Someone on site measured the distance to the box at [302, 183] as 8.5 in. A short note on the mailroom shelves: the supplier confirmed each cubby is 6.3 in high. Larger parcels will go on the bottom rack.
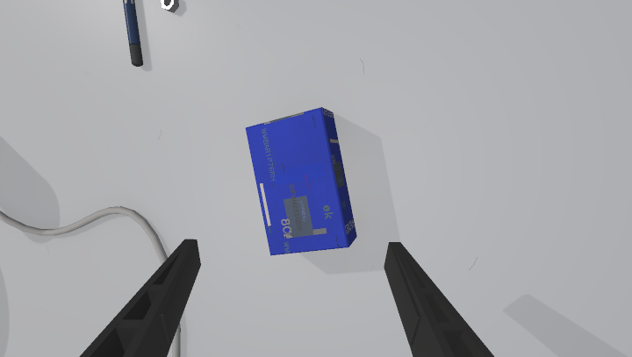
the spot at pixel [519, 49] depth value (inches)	7.9
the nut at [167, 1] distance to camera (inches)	10.6
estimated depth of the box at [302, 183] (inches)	8.5
